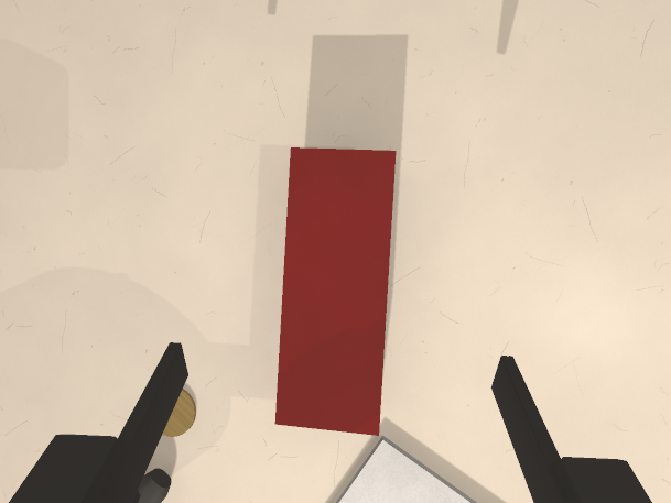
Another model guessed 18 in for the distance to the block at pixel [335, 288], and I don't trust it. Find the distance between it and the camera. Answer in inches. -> 6.5 in
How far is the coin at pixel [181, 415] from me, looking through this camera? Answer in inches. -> 7.9 in
